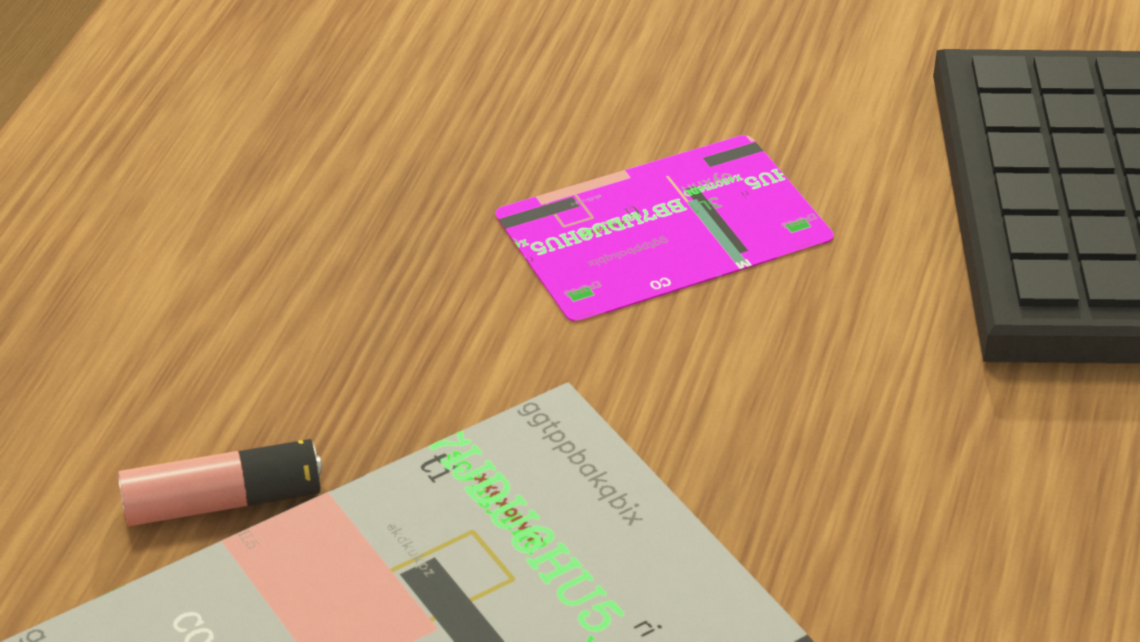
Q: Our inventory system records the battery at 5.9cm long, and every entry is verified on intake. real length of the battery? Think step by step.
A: Physical size ≈ 5.9 cm, as given
So the length is 5.9 cm.
